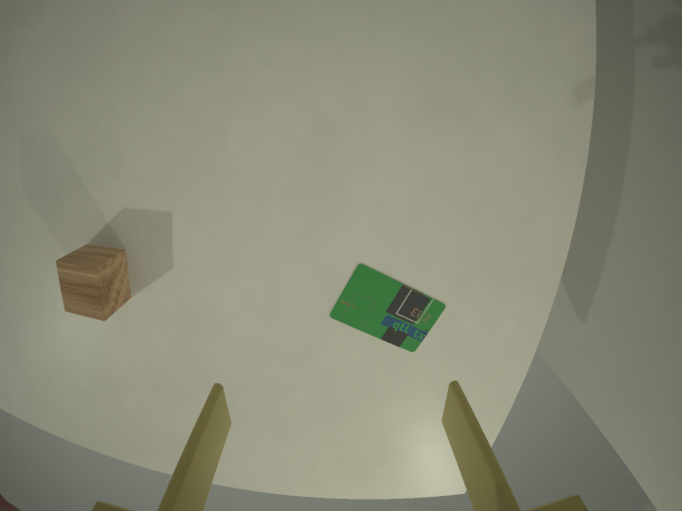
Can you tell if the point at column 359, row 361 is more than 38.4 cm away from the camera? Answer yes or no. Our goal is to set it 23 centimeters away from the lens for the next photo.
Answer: no
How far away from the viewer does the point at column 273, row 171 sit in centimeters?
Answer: Around 24.8 cm.
